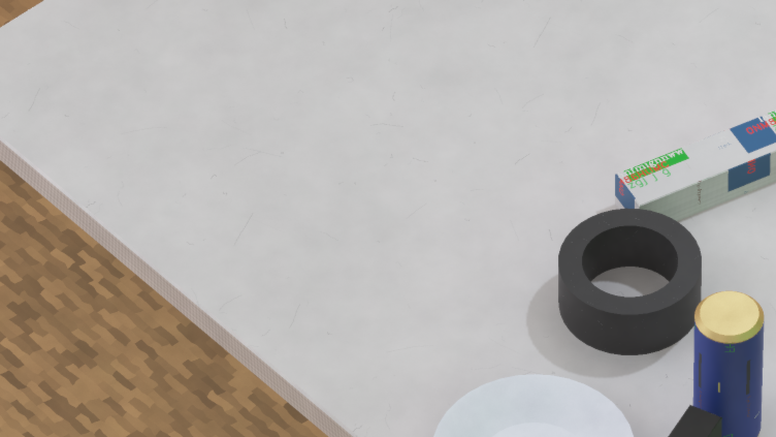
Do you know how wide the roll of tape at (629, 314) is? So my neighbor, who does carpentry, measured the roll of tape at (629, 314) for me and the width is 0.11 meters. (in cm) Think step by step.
True span ≈ 11.0 cm (given)
There's nothing to calculate: the width is 11.0 cm.
